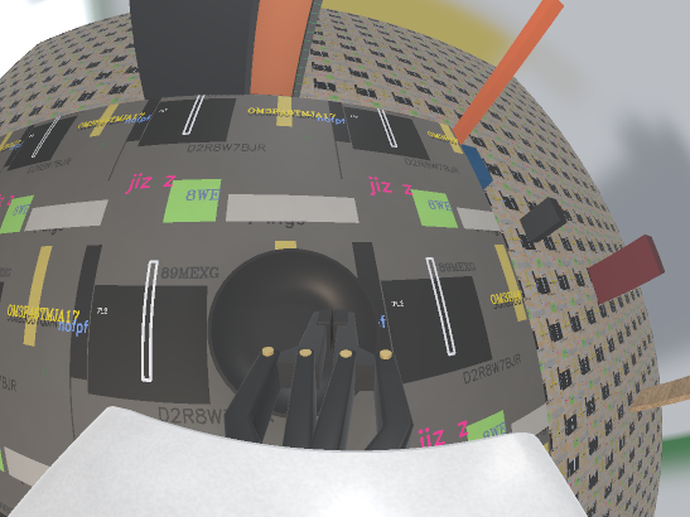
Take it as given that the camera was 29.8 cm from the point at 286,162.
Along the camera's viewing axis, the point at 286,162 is 29.8 cm out.
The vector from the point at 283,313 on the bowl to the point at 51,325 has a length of 23.9 cm.
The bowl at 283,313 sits 22.2 cm from the camera.
